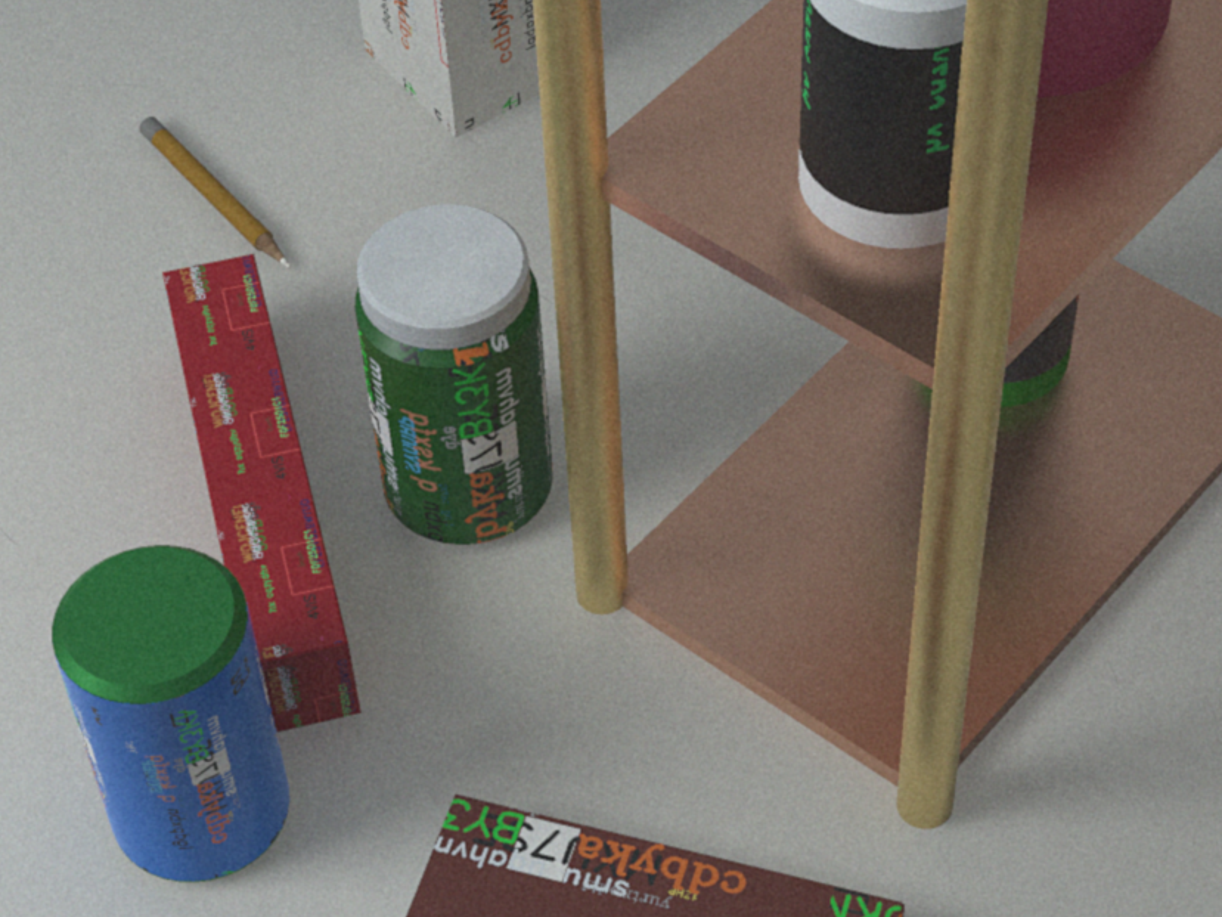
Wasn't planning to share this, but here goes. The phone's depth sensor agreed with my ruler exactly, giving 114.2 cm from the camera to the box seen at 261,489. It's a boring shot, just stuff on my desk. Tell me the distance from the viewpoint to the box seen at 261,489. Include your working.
Distance = 114.2 cm (given)
Answer: 114.2 cm
